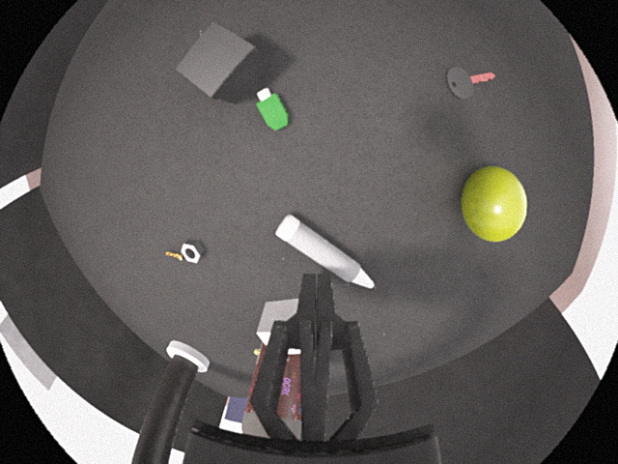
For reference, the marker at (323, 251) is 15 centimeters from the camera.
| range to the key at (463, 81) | 9 centimeters |
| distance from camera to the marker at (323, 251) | 15 centimeters |
